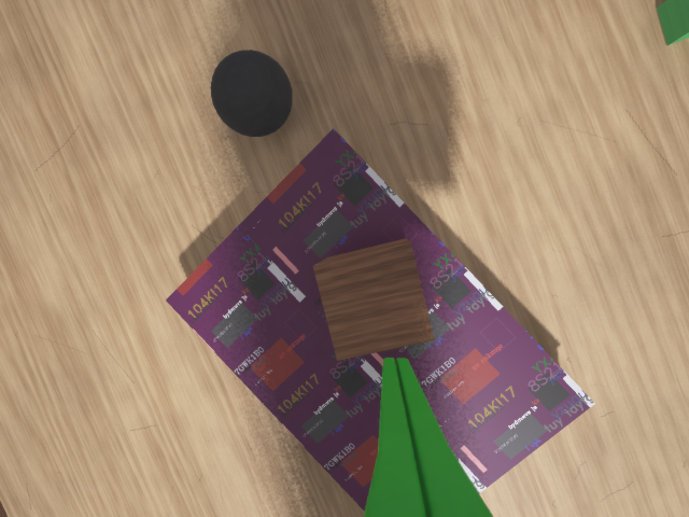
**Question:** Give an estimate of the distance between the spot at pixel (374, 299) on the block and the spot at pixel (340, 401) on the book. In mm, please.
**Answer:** 79

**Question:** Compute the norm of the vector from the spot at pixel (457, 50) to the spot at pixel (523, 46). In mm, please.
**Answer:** 36

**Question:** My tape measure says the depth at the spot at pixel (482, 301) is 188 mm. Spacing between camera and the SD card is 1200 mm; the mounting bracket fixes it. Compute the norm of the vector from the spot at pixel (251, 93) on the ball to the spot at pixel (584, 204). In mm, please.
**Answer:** 189

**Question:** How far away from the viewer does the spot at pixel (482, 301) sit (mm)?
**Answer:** 188

